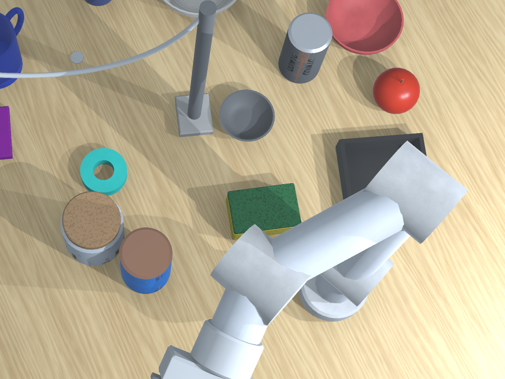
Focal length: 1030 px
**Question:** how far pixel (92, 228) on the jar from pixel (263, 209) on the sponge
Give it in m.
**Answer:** 0.26

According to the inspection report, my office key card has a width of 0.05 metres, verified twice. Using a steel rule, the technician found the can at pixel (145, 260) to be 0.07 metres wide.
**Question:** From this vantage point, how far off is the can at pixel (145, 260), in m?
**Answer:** 1.39

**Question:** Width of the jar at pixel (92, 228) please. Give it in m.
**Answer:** 0.09

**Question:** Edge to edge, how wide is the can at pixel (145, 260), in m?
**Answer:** 0.07

